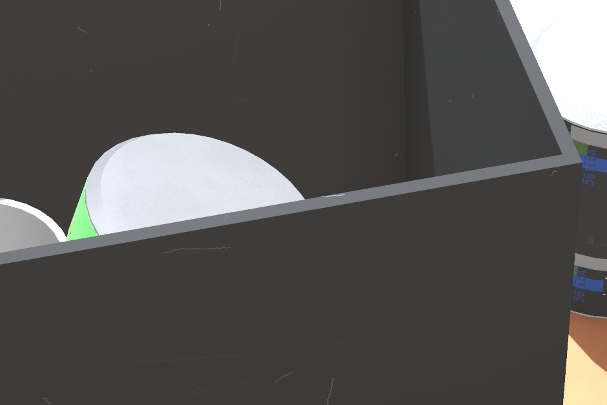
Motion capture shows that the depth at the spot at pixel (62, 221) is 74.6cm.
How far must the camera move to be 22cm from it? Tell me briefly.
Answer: It works out to 52.6cm.
